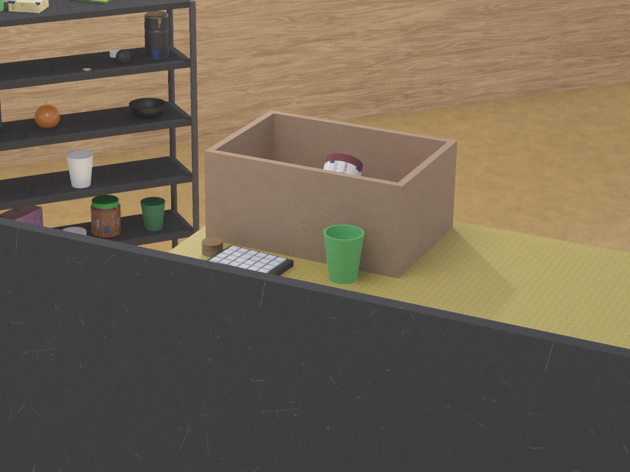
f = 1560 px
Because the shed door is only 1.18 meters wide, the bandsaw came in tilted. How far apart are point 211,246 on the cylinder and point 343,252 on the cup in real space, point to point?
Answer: That's roughly 0.26 meters.
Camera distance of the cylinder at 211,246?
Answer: The camera is 2.74 meters from the cylinder at 211,246.
